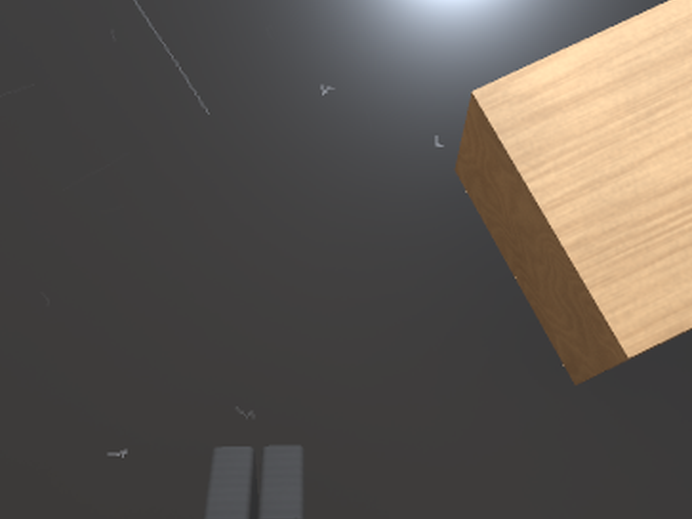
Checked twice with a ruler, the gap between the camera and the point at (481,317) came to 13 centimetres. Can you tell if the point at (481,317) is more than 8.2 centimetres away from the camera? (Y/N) Y
